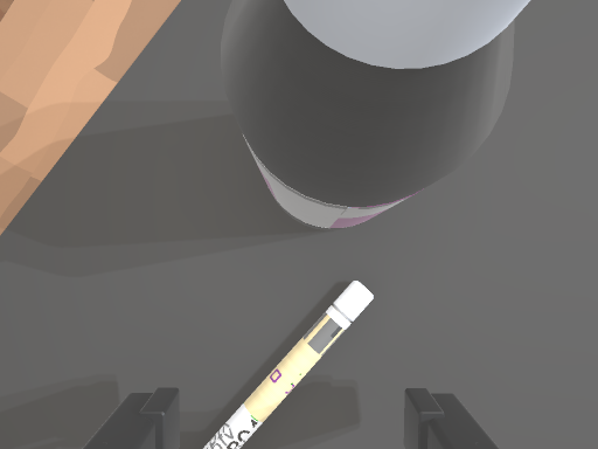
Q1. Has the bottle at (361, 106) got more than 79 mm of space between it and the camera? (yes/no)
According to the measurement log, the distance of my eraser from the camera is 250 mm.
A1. No.

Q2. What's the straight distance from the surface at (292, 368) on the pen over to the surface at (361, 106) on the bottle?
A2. Going straight from the surface at (292, 368) on the pen to the surface at (361, 106) on the bottle covers 120 mm.

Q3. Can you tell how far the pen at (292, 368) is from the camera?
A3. The camera is separated from the pen at (292, 368) by 157 mm.

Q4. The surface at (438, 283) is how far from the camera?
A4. The camera sees the surface at (438, 283) at a depth of 168 mm.

